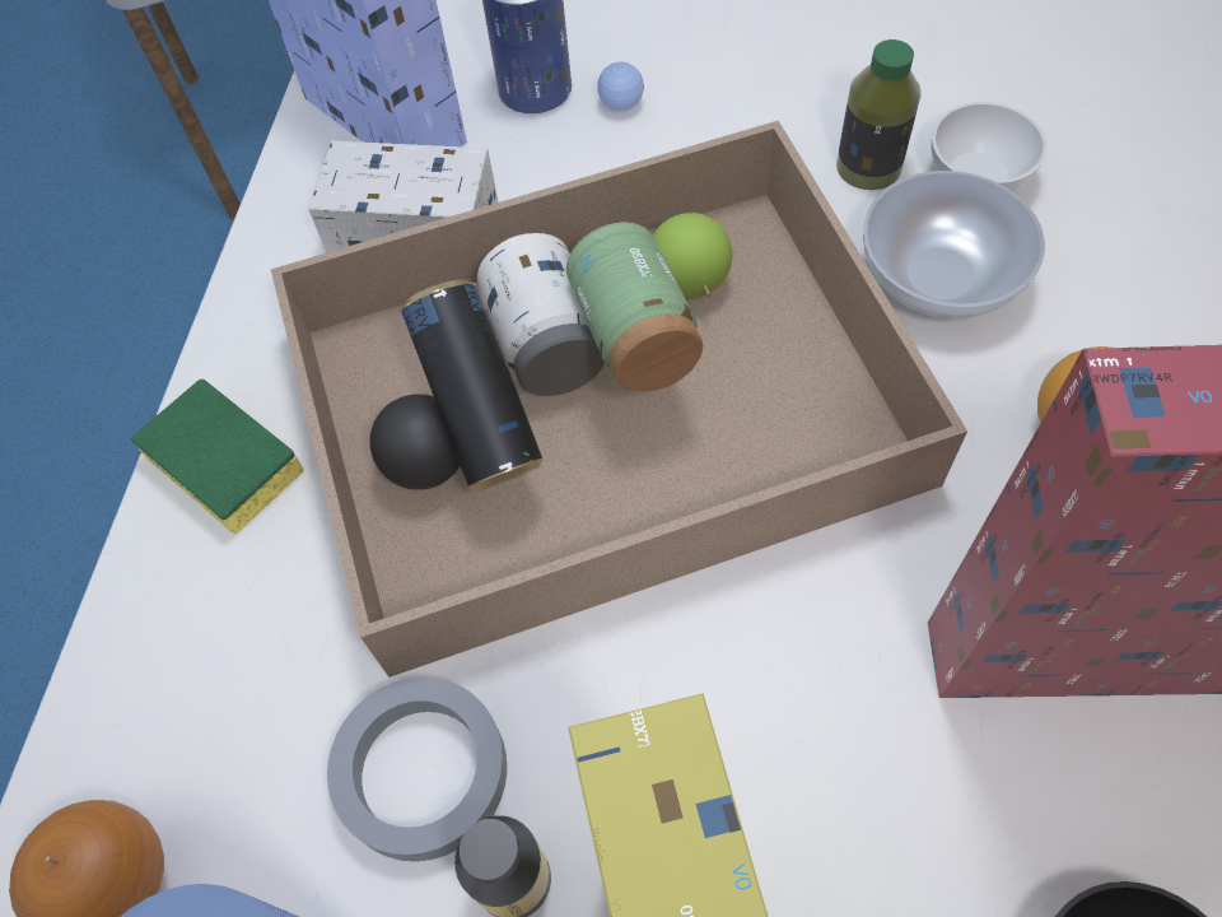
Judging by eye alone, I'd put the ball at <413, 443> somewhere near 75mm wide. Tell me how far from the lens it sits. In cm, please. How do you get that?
Physical span ≈ 5.3 cm
Edges: (373, 459), (445, 431)
Span in pixels = √((445 − 373)² + (459 − 431)²) = 77 px
Focal length ≈ 1080 px
Distance from the camera = focal length × physical span ÷ span in pixels = 1080 × 5.3 ÷ 77 = 74.3 cm
